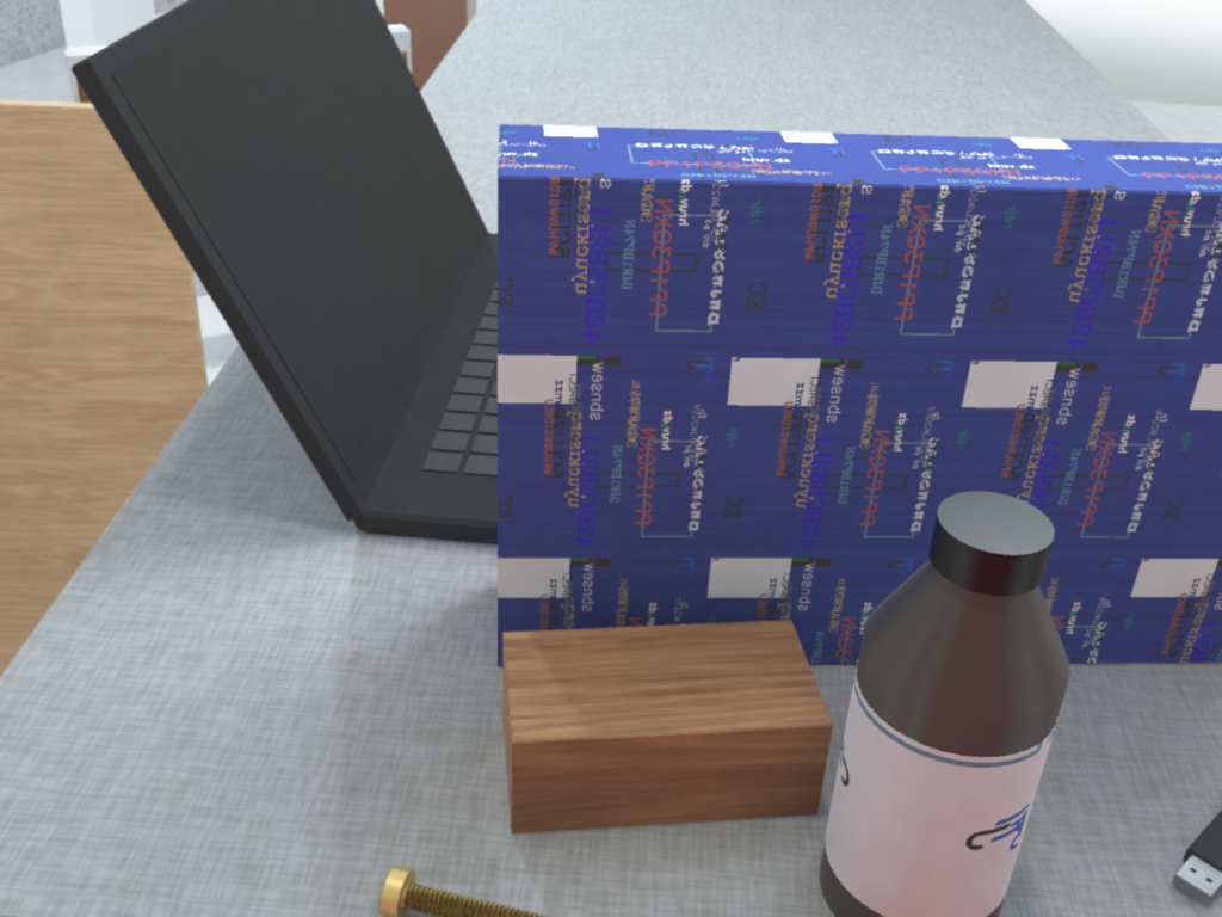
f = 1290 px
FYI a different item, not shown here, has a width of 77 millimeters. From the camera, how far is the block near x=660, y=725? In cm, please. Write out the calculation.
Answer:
True size ~ 10.4 cm
Opposite edges: (504, 733), (830, 718)
Apparent size = sqrt((830 - 504)**2 + (733 - 718)**2) = 326 px
Distance = focal length * true size / apparent size = 1290 * 10.4 / 326 = 41.2 cm
